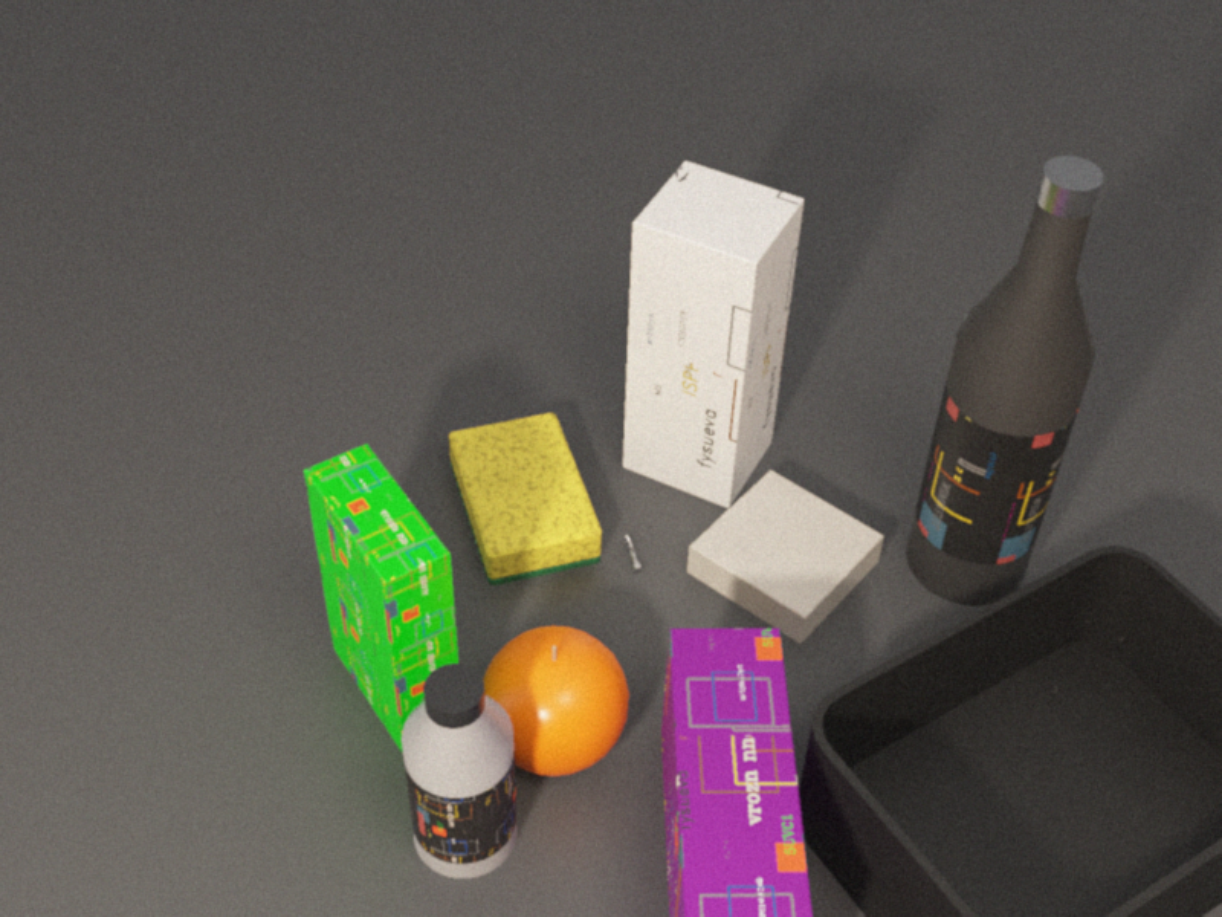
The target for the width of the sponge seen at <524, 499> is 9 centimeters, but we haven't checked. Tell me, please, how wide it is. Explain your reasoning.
Distance: about 101.4 cm
Opposite edges: (468, 515), (580, 479)
Span in pixels = sqrt((580 - 468)^2 + (515 - 479)^2) = 118 px
Focal length: about 1600 px
True span = distance * span in pixels / focal length = 101.4 * 118 / 1600 = 7.5 cm
